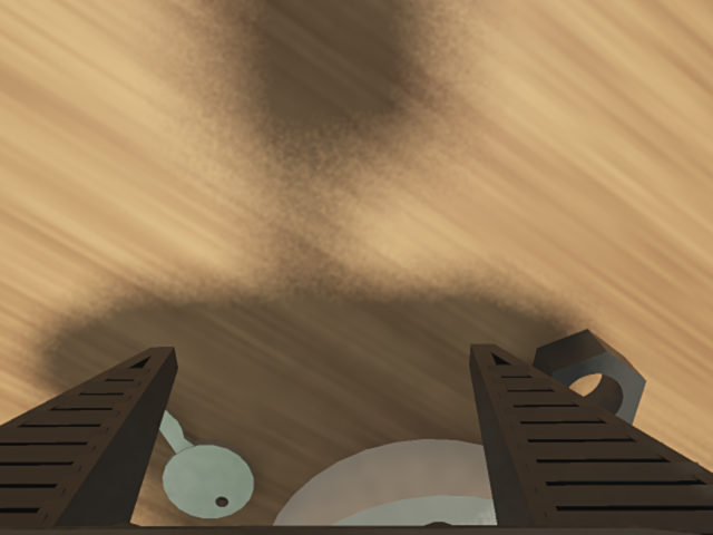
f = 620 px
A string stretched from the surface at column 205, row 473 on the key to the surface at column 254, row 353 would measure 4.1 centimetres.
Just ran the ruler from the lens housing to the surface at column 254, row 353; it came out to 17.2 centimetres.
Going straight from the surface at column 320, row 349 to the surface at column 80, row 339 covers 6.5 centimetres.
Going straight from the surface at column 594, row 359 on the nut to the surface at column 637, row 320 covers 2.2 centimetres.
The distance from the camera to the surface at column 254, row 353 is 17.2 centimetres.
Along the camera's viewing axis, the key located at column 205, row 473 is 18.2 centimetres out.
